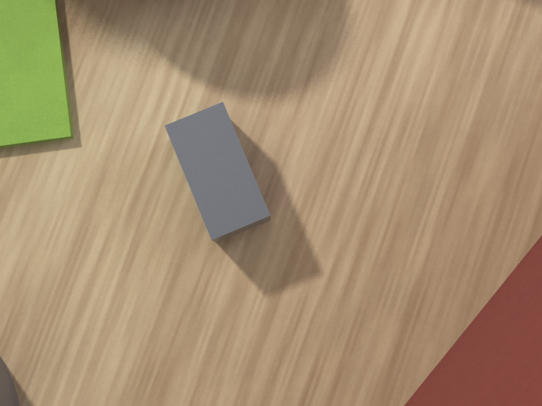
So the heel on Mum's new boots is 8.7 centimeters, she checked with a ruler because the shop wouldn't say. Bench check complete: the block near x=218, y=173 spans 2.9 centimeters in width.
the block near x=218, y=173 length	5.9 centimeters
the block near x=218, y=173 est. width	2.9 centimeters
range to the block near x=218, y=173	36.7 centimeters
